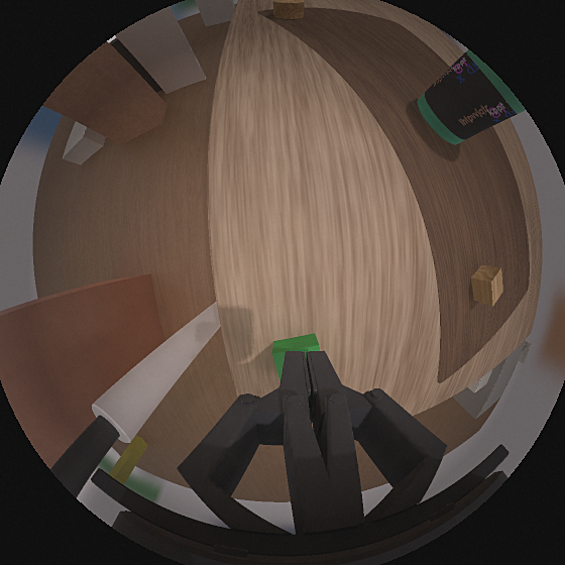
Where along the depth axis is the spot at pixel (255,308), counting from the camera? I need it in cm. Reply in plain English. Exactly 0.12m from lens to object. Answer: The depth is 12 cm.
